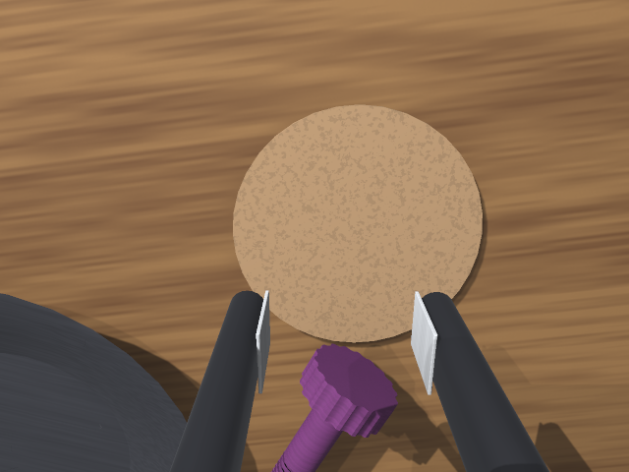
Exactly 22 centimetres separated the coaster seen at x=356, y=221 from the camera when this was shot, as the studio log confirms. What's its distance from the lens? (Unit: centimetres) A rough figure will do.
22 centimetres
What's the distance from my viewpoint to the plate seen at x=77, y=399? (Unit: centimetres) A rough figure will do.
25 centimetres
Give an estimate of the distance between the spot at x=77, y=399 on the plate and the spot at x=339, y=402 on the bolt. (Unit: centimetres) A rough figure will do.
14 centimetres
